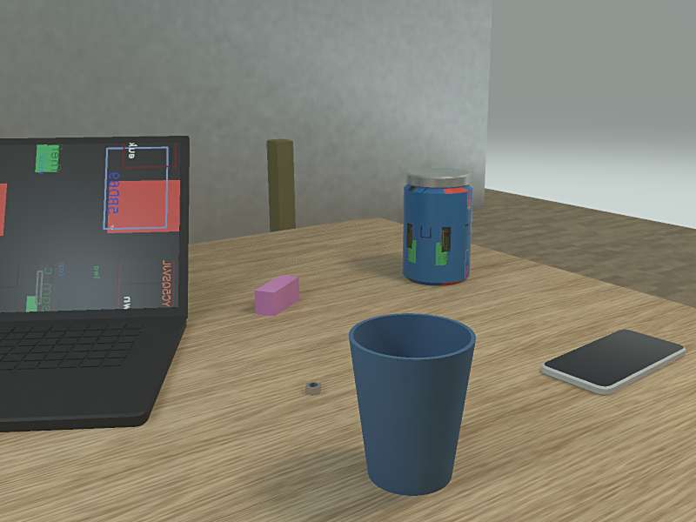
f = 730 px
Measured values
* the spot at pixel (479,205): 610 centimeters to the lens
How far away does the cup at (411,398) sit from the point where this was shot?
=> about 45.6 centimeters
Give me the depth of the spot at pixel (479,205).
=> 610 centimeters
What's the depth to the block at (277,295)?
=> about 82.7 centimeters
